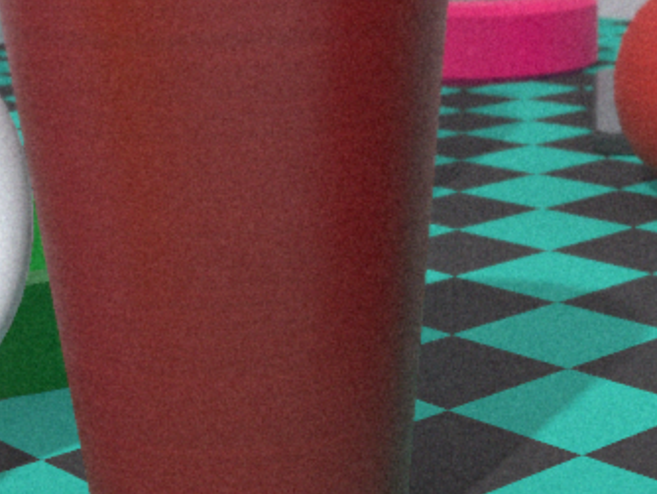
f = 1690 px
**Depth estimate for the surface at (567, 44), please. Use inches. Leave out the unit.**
29.8

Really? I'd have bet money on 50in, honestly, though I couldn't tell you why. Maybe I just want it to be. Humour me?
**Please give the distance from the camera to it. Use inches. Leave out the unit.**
29.8

